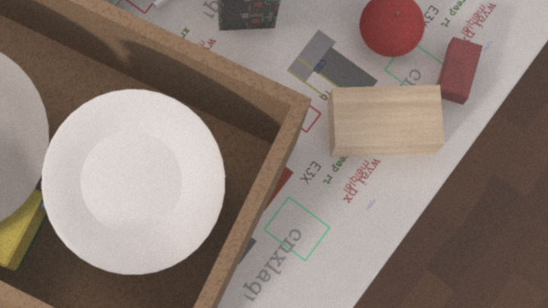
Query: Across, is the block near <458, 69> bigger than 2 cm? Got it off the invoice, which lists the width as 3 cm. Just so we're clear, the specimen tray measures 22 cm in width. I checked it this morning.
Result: Yes.
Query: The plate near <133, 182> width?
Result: 15 cm.
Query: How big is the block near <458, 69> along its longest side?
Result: 6 cm.
